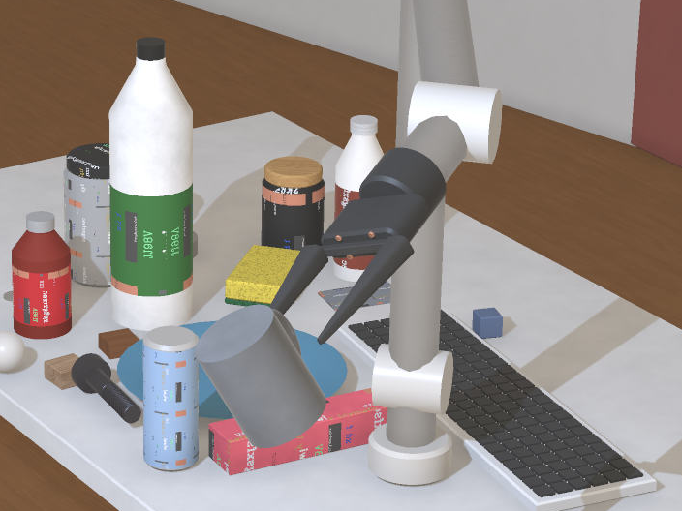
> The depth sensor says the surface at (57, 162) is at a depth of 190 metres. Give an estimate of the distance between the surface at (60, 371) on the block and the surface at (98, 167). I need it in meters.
approx. 0.3 metres
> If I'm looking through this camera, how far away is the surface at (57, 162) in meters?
About 3.4 metres, going by the photo. Is 190 metres a typo?
